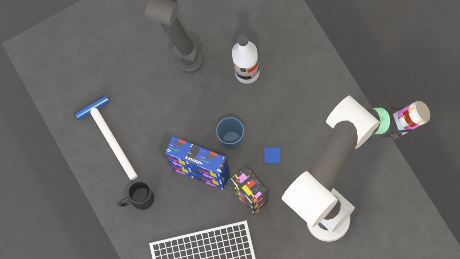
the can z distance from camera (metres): 3.64
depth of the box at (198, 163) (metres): 3.78
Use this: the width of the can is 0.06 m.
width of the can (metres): 0.06
